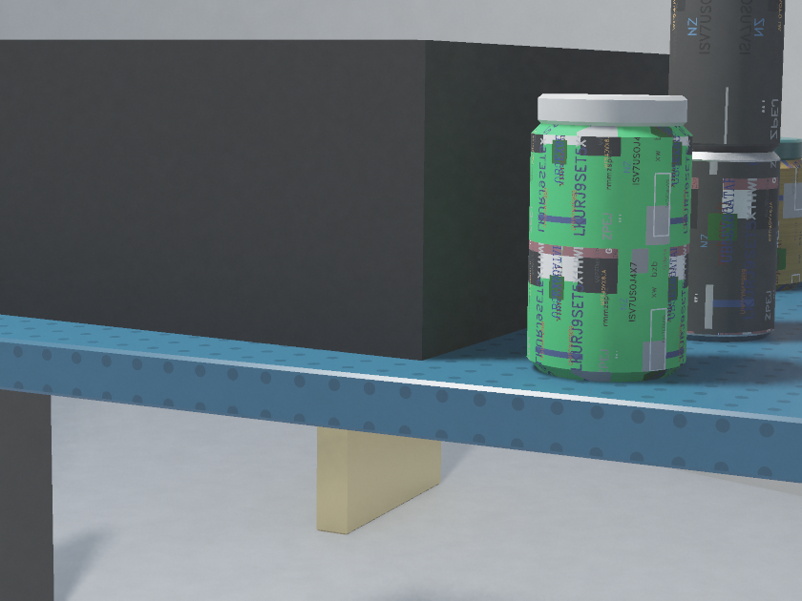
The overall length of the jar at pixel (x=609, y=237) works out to 14 cm.
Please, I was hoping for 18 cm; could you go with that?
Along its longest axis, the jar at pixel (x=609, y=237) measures 14 cm.
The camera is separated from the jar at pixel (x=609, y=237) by 77 cm.
